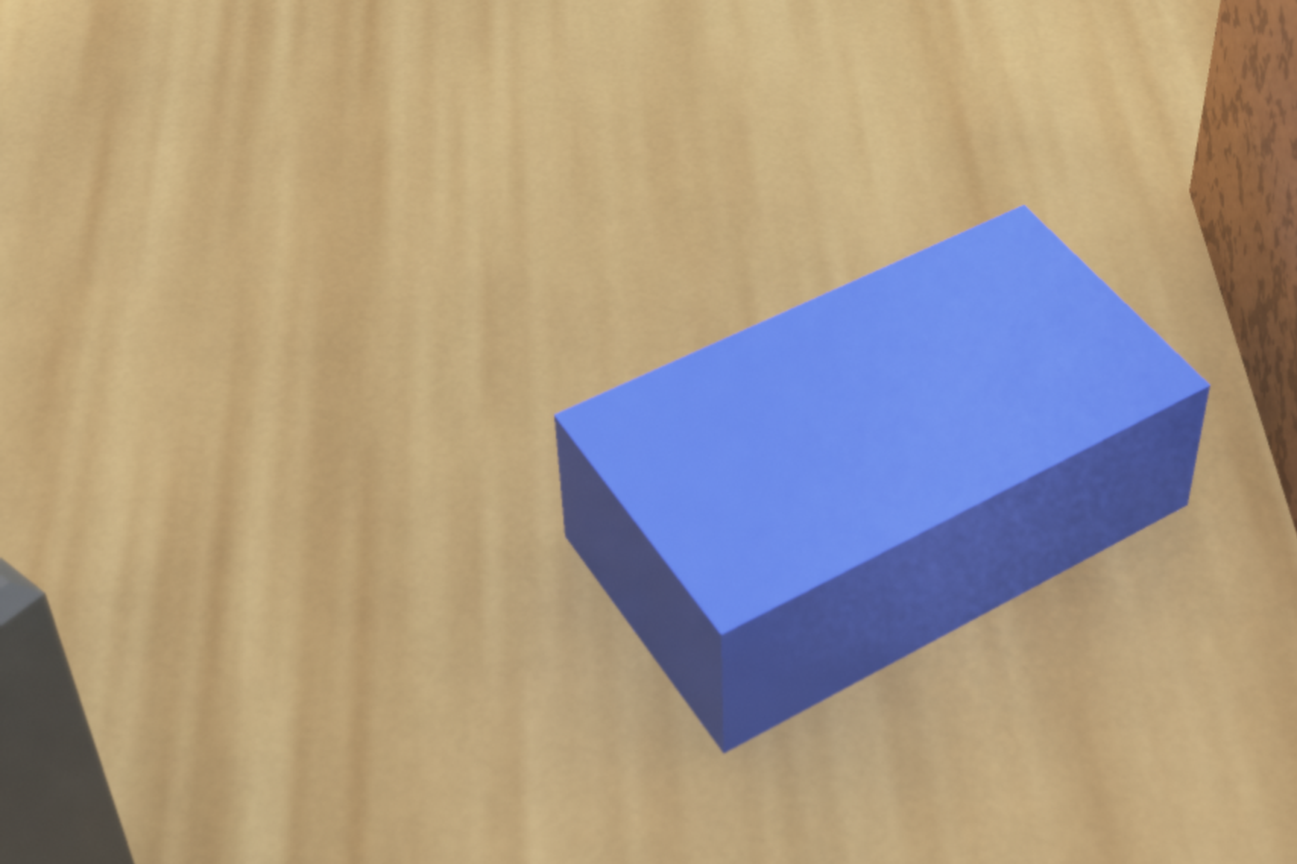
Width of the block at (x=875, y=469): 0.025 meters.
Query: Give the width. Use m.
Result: 0.025 meters
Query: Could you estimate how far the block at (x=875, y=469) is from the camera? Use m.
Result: 0.157 meters
